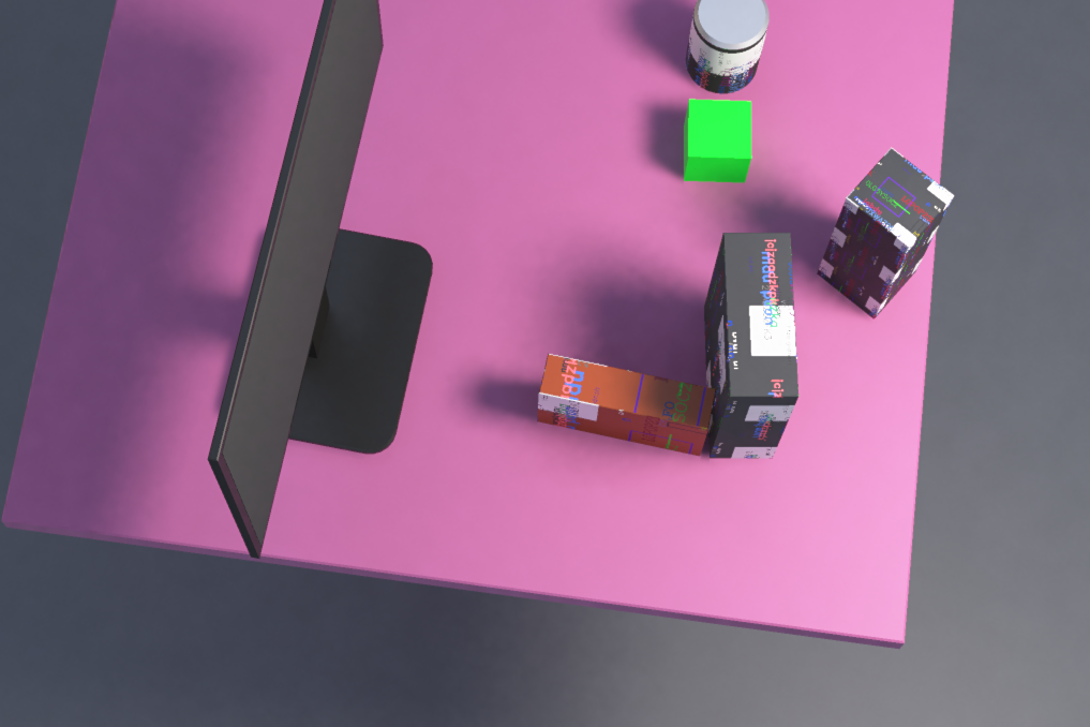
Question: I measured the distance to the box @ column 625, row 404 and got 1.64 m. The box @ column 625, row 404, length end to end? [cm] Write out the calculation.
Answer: Distance ≈ 164.0 cm (given)
Edge pixels: (540, 386), (709, 423)
Span in the image = sqrt((709 - 540)^2 + (423 - 386)^2) = 173 px
Focal length ≈ 2230 px
Actual span = distance * span in the image / focal length = 164.0 * 173 / 2230 = 12.7 cm
